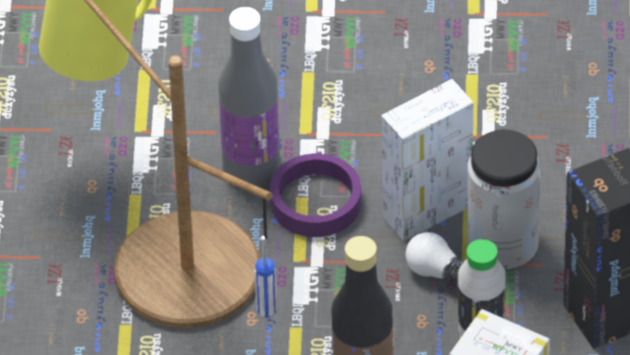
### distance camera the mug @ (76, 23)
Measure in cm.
528

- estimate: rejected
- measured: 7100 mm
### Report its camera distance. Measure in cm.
710

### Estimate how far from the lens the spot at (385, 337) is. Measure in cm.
698

